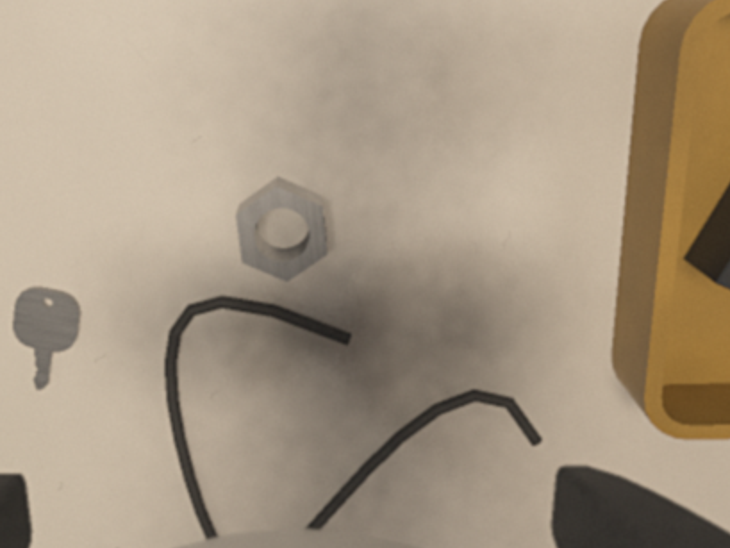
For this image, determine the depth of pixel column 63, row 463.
Approximately 14 inches.

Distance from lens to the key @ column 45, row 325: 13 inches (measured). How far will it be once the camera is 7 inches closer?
6 inches.

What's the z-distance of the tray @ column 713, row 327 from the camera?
Approximately 13.7 inches.

